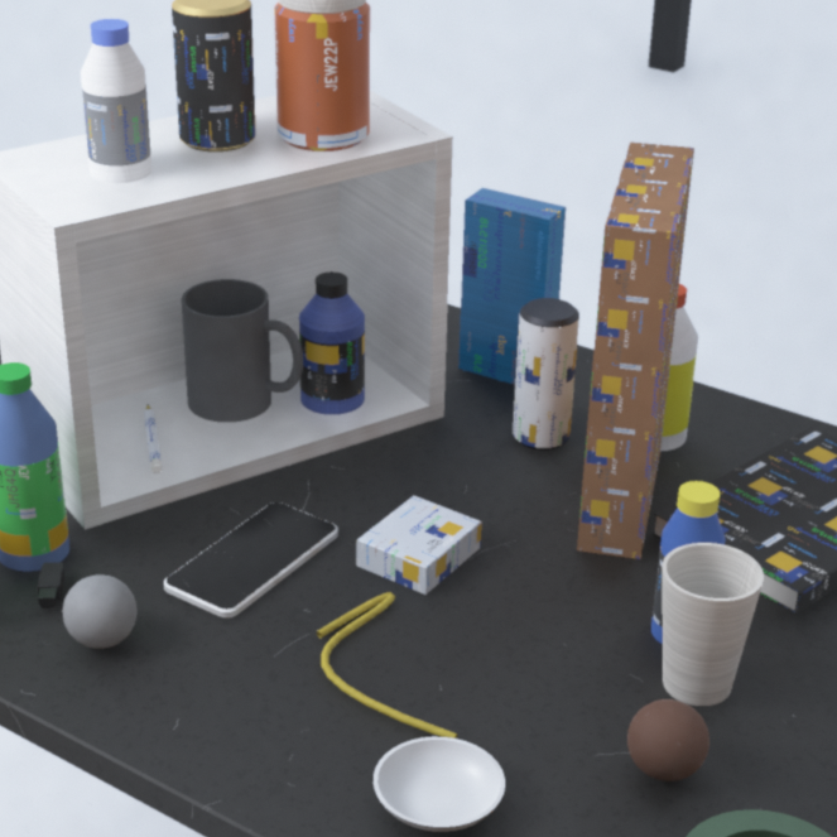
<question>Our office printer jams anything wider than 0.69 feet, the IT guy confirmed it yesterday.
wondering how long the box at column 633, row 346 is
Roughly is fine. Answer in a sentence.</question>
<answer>The true length of the box at column 633, row 346, not its pixel size, is 1 foot.</answer>
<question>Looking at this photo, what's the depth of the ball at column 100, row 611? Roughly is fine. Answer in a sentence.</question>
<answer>The z-distance from the camera to the ball at column 100, row 611 is 4 feet.</answer>
